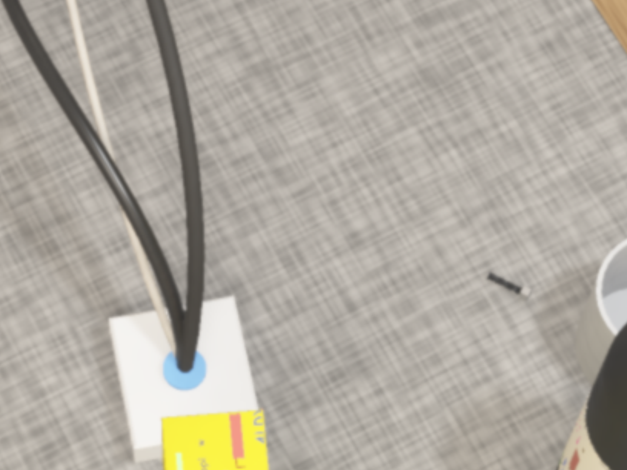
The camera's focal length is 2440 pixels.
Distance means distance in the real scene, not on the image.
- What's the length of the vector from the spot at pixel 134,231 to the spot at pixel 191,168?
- I'd say 0.07 meters.
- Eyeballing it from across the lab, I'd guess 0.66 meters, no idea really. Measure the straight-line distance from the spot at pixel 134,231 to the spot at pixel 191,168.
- 0.07 meters or so.
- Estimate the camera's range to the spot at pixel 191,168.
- About 1.48 meters from the camera.
